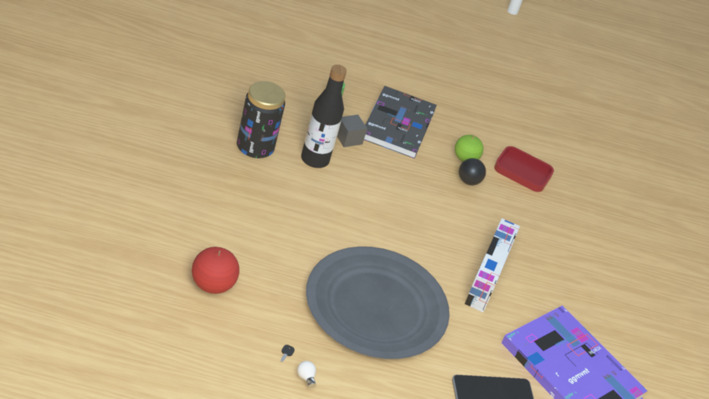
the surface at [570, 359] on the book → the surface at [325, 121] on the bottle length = 0.65 m
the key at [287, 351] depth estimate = 2.12 m
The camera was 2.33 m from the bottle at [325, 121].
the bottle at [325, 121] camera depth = 2.33 m
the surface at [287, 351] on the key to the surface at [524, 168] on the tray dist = 0.74 m
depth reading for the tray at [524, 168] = 2.55 m
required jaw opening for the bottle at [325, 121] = 0.06 m
